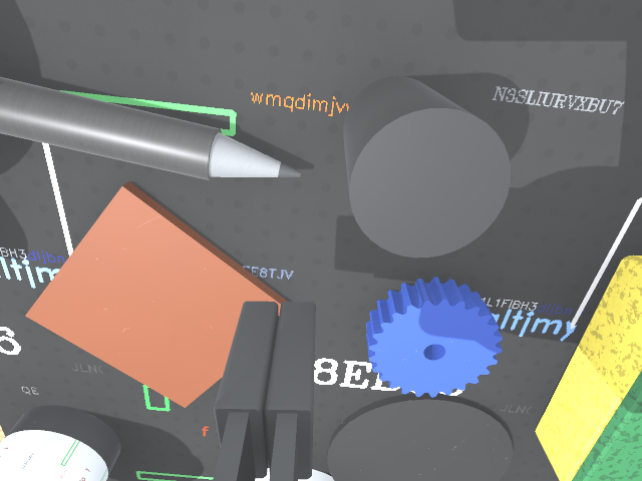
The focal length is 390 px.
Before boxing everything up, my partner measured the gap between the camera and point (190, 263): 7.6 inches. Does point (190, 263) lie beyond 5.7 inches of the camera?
yes
